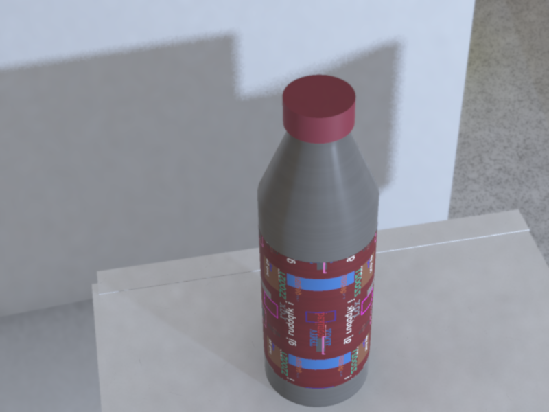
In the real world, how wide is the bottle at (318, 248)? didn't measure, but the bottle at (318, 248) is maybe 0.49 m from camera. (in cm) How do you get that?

Distance from the camera ≈ 46.1 cm
Endpoints: (259, 241), (376, 241)
Apparent size = 376 − 259 = 117 px
Focal length ≈ 1030 px
Actual size = distance from the camera × apparent size / focal length = 46.1 × 117 / 1030 = 5.2 cm
